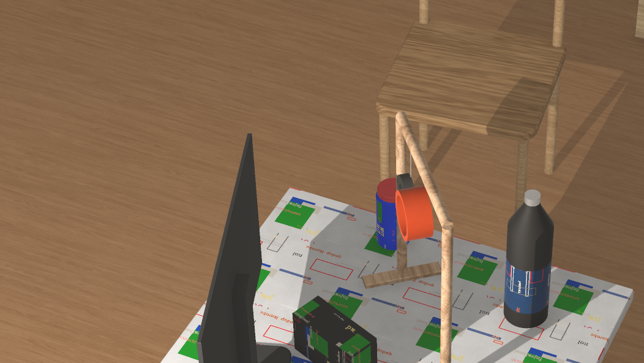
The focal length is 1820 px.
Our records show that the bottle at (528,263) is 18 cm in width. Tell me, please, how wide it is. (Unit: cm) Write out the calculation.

True size ≈ 18.0 cm (given)
No estimate is needed, so the answer is 18.0 cm.
